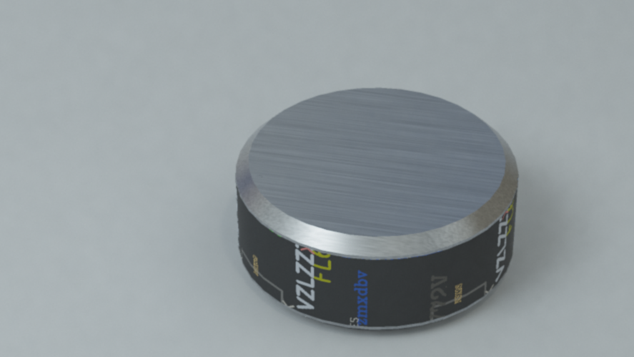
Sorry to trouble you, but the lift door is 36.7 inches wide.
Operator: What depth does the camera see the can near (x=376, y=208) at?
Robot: about 20.2 inches
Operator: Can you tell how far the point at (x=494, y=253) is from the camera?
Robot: about 20.5 inches
